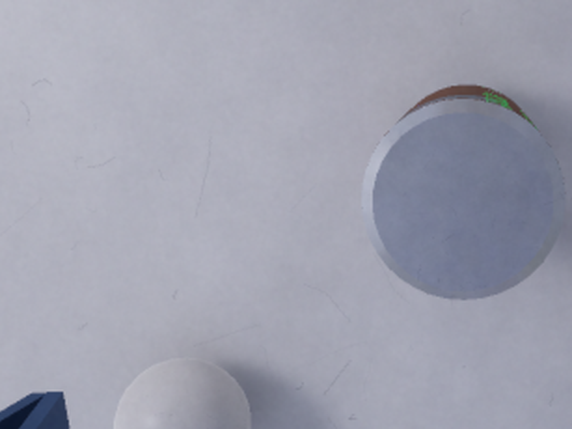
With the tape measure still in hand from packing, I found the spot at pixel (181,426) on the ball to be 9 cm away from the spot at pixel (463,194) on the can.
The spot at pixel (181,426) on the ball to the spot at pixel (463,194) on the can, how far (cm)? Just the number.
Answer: 9
